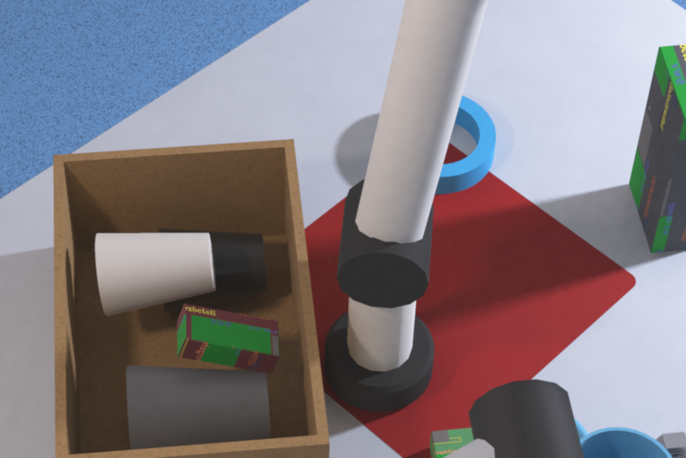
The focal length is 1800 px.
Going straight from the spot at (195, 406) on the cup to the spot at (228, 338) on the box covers 58 mm.
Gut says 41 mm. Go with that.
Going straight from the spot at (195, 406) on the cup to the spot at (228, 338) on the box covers 58 mm.
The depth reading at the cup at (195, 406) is 1390 mm.
